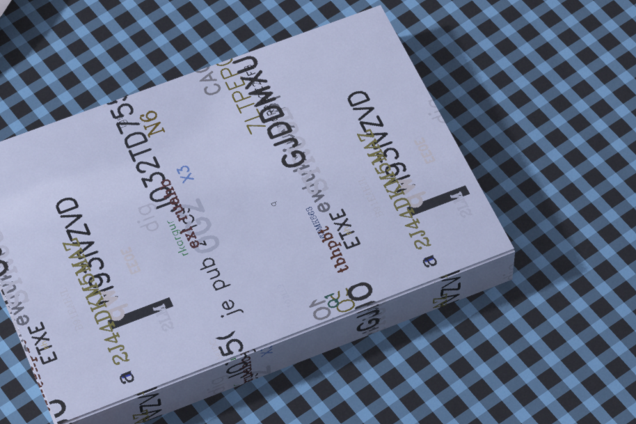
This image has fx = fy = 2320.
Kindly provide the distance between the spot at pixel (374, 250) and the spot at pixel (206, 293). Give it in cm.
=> 6.8 centimeters
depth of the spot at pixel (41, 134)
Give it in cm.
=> 94.1 centimeters
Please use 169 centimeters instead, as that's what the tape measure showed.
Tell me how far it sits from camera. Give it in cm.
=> 169 centimeters
